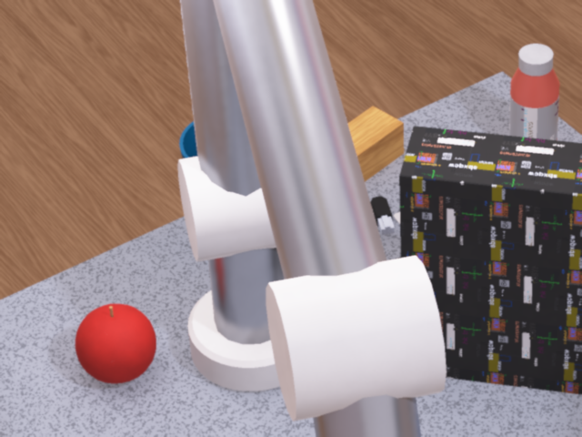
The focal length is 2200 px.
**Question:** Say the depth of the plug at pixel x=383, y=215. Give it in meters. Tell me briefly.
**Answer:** That's 1.92 m.

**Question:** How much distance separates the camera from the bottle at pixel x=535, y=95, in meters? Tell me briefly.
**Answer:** Estimated at 1.93 m.

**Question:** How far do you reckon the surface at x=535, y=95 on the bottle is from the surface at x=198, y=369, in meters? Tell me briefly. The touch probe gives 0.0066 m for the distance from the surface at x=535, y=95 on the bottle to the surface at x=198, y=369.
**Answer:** Roughly 0.4 m. The 0.0066 m figure must have the wrong number or unit.

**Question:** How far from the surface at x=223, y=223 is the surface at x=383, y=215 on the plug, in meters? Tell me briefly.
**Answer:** Roughly 0.28 m.

